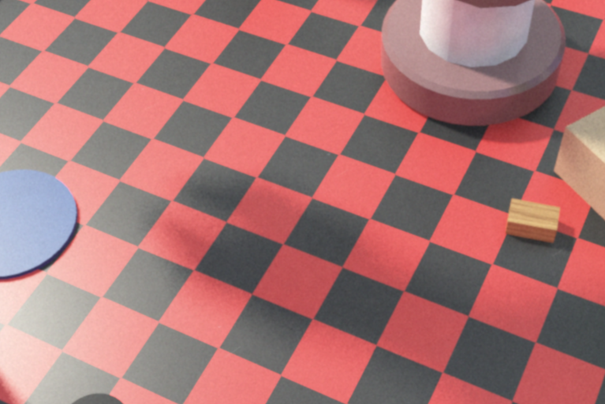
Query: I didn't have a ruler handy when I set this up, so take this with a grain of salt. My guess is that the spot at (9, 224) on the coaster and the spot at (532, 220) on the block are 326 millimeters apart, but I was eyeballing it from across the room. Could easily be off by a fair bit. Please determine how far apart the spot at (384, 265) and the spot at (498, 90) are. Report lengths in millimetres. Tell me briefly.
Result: ~153 millimeters
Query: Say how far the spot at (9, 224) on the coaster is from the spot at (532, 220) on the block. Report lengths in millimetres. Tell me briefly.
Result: It's about 351 millimeters.
